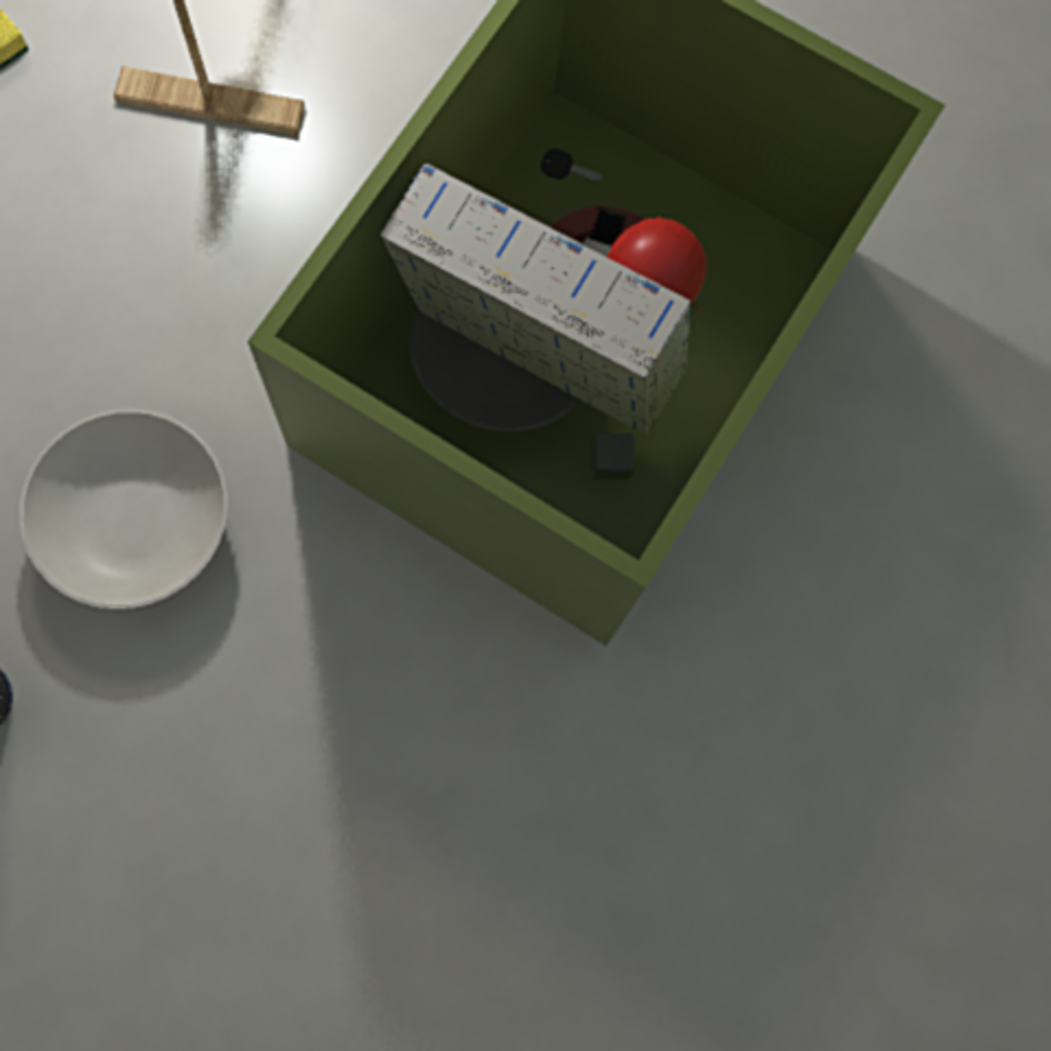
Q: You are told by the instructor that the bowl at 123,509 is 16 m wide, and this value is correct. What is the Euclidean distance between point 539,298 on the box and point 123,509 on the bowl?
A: 39.1 cm
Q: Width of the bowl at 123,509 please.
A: That 16 m doesn't fit this picture. I'd estimate 15.6 cm.
